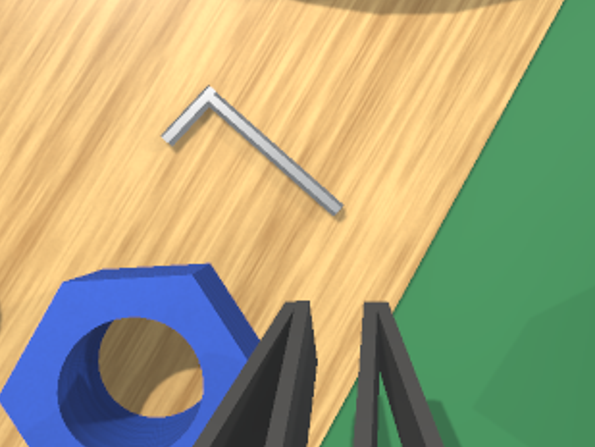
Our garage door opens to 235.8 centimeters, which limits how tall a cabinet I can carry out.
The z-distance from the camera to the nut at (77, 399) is 11.8 centimeters.
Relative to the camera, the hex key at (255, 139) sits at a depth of 12.5 centimeters.
